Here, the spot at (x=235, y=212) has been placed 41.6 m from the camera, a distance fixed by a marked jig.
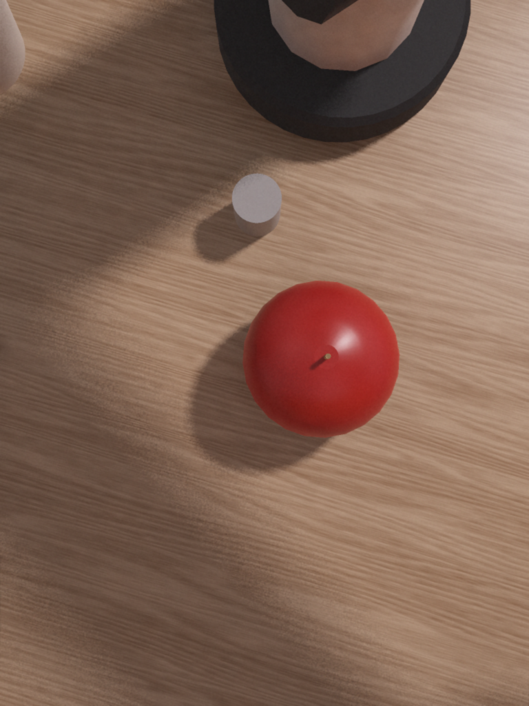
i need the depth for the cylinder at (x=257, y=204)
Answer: About 41.2 centimetres from the camera.
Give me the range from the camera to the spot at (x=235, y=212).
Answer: 41.6 m can't be right. It looks like about 41.6 centimetres.
